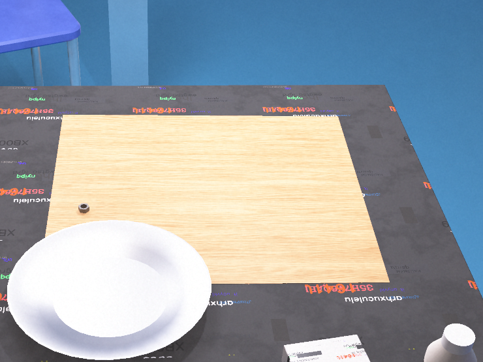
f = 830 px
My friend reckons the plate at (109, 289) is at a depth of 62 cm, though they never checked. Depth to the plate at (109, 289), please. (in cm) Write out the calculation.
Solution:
Real span ≈ 23.3 cm
Opposite edges: (7, 289), (210, 289)
Span in the image = 210 − 7 = 203 px
Depth = focal length × real span ÷ span in the image = 830 × 23.3 ÷ 203 = 95.3 cm
